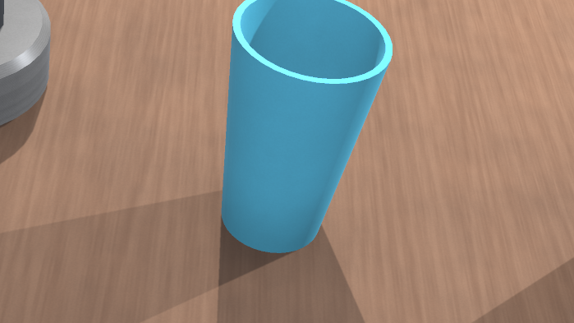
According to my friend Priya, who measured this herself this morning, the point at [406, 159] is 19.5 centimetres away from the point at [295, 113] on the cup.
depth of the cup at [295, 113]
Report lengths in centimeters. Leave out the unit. 55.7
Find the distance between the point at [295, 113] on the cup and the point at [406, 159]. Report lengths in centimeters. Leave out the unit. 19.5
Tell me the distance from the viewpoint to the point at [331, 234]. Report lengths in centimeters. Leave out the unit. 66.2
